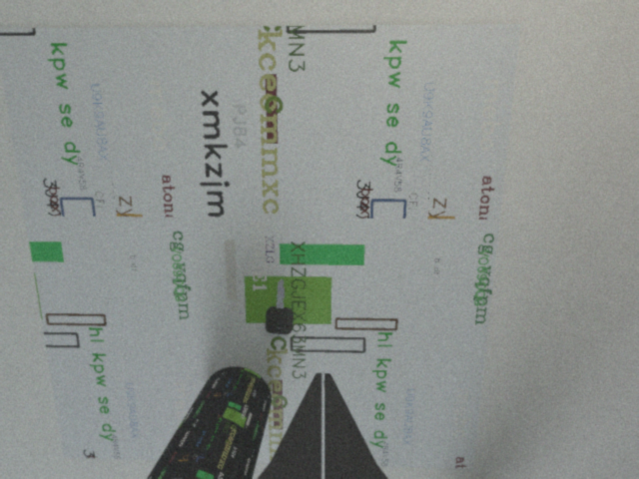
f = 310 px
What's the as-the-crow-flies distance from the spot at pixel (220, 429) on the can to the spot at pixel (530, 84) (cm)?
35 centimeters.
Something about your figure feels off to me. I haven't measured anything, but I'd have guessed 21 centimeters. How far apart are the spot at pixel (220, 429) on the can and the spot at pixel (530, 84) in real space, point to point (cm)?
35 centimeters.
